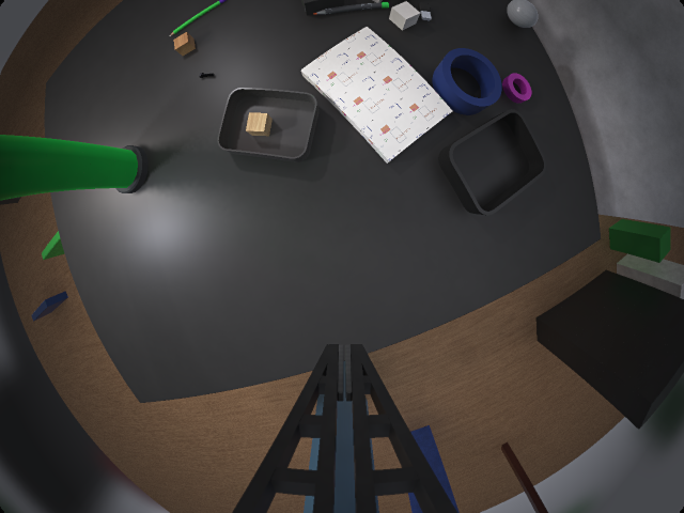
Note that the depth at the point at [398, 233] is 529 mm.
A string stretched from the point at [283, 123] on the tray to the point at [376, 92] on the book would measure 196 mm.
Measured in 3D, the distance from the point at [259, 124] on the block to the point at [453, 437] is 3000 mm.
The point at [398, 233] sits 529 mm from the camera.
